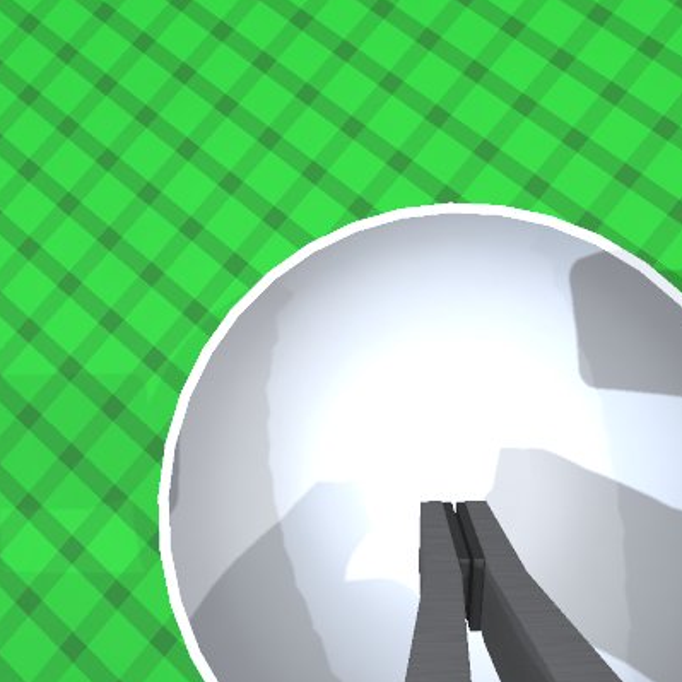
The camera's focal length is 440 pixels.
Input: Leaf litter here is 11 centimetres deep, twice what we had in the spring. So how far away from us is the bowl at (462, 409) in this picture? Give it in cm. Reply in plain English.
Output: The bowl at (462, 409) has a depth from the camera of 16.8 centimetres.
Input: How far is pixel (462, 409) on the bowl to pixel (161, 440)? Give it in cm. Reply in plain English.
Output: Pixel (462, 409) on the bowl and pixel (161, 440) are 12.4 centimetres apart.
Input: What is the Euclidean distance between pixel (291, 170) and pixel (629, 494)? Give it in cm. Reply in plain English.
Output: The 3D distance between pixel (291, 170) and pixel (629, 494) comes to 18.4 centimetres.
